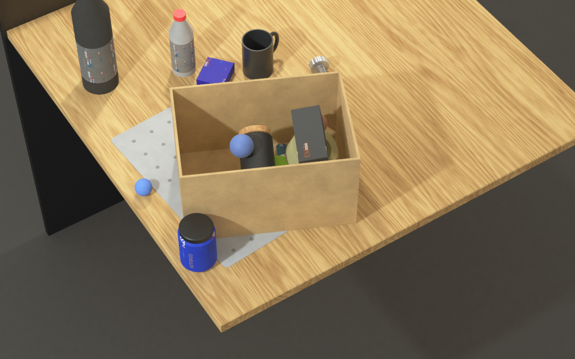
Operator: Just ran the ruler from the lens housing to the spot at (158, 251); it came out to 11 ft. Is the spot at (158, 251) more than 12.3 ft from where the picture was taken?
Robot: No.
